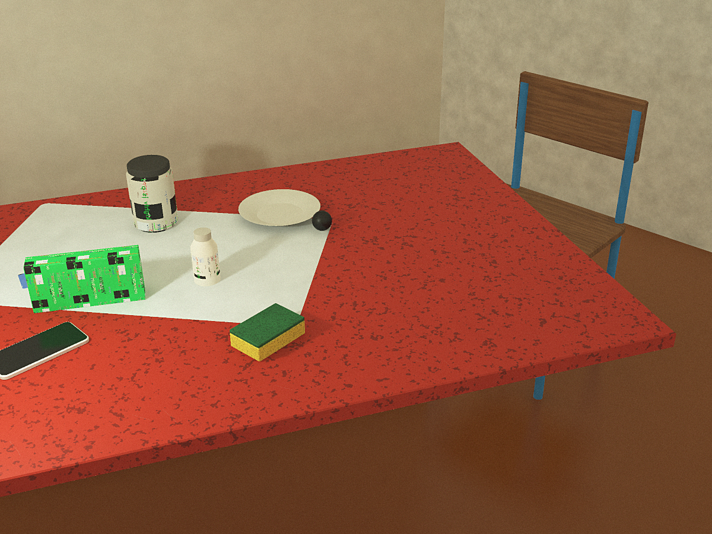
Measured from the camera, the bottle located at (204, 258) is 5 ft away.
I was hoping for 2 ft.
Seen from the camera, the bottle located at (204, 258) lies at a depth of 5 ft.
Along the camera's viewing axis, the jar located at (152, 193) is 6 ft out.
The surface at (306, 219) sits 6 ft from the camera.
